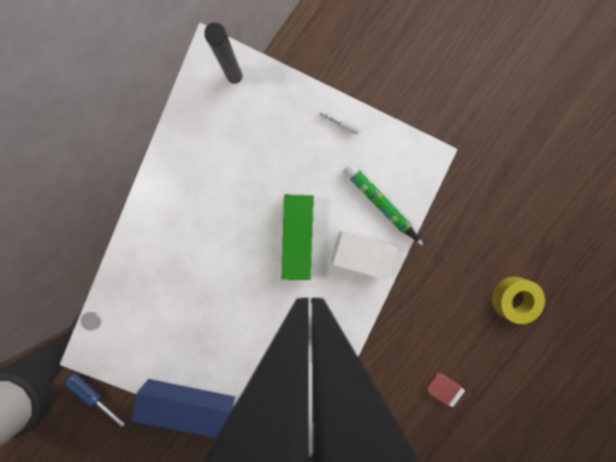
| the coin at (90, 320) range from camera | 38 centimetres |
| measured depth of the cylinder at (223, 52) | 29 centimetres |
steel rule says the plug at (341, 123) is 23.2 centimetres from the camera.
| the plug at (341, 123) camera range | 23.2 centimetres |
